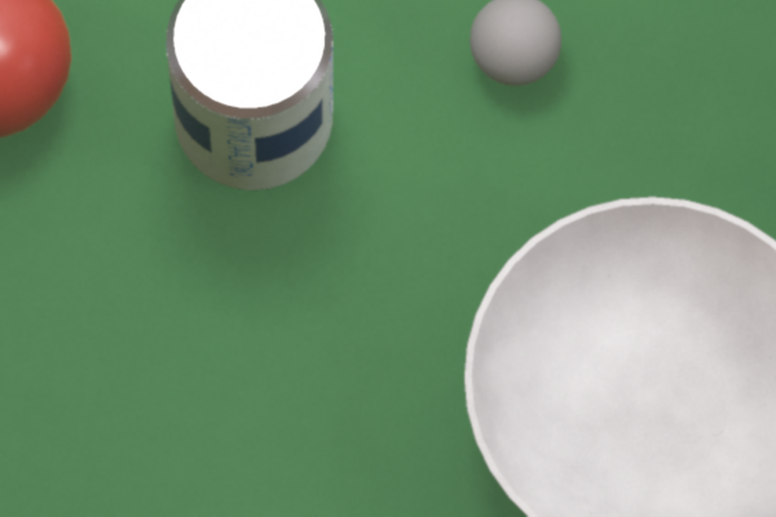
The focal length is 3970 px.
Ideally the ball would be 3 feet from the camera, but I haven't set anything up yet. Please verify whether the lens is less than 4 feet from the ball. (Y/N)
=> N
